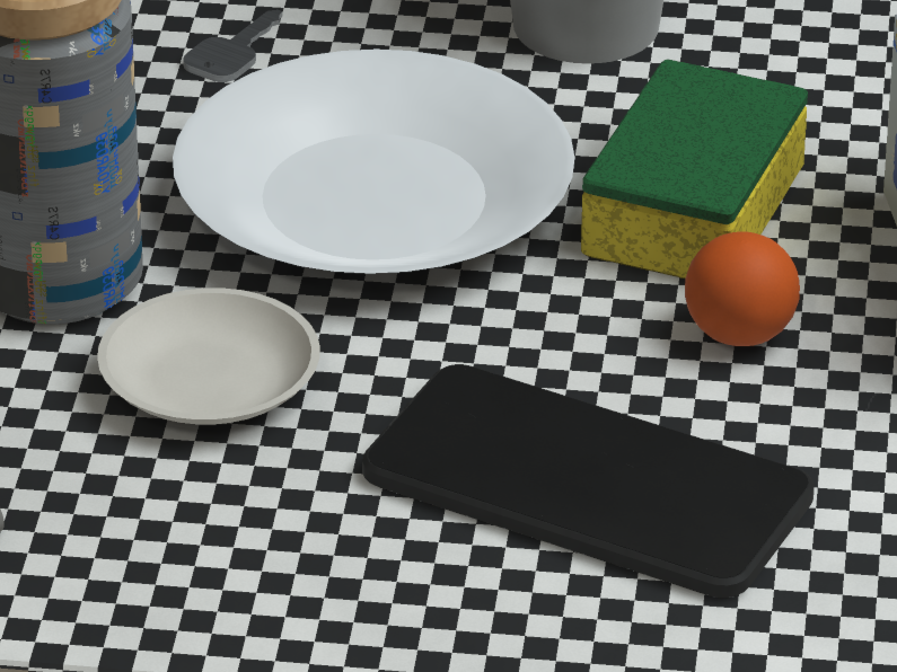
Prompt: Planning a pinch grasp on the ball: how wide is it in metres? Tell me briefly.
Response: Something like 0.04 m.

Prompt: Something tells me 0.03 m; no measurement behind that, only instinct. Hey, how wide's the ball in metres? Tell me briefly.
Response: Maybe 0.04 m.

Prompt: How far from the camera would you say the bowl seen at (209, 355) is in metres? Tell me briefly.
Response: About 1.61 m from the camera.

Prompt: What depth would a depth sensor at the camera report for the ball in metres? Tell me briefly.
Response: The depth is 1.6 m.

